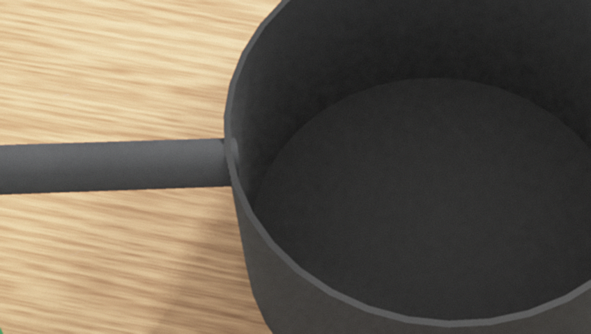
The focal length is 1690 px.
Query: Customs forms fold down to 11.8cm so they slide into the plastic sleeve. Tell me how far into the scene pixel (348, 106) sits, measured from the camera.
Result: around 88.6cm
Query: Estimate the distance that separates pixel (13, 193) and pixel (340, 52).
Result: around 19.8cm
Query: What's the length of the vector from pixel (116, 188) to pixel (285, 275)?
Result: around 8.4cm
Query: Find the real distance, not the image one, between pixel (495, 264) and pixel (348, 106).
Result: around 11.8cm
